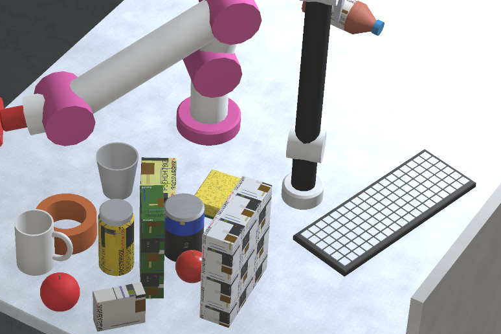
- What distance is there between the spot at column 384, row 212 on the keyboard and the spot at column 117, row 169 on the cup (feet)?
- 1.6 ft
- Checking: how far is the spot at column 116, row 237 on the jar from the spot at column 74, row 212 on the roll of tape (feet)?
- 0.6 ft
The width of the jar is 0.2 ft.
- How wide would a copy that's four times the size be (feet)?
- 0.8 ft
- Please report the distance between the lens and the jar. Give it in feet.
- 11.3 ft
